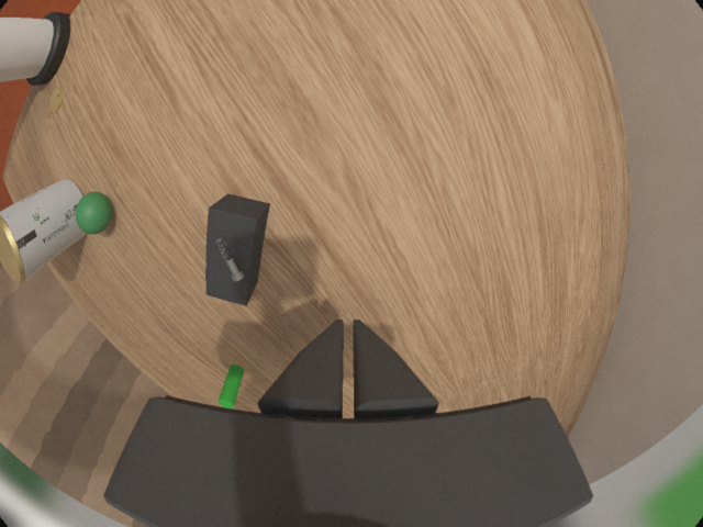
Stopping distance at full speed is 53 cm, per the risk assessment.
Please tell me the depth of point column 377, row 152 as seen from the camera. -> Roughly 18.9 cm.
